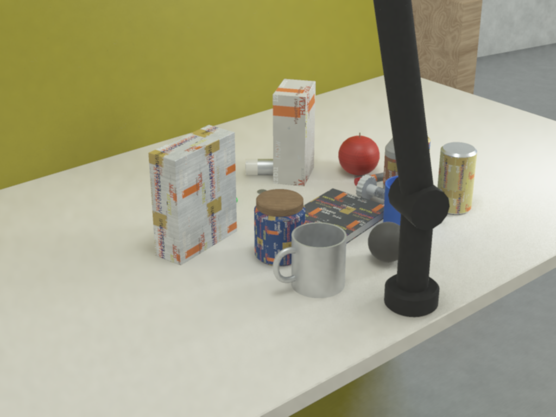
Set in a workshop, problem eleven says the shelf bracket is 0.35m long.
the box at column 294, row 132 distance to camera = 1.78m
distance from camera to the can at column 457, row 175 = 1.68m
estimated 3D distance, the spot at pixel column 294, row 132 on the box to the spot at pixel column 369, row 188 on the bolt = 0.18m
